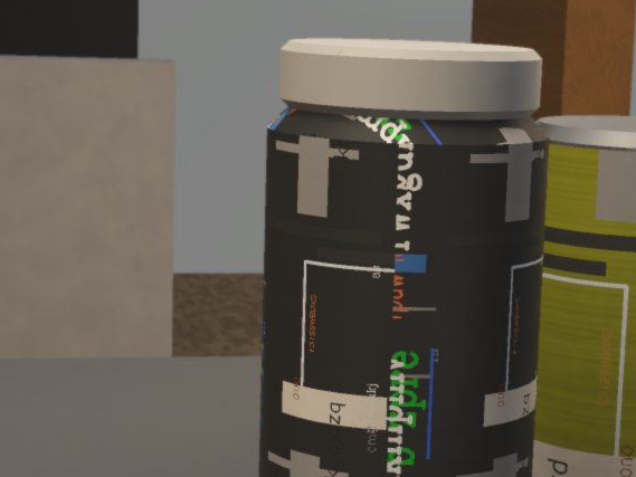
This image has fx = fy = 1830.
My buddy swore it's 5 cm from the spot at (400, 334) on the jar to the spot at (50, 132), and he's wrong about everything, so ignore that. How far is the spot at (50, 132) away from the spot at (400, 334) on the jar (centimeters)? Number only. 262.7
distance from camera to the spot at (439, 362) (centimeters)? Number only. 40.3
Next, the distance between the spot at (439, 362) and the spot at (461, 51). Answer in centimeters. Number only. 6.8
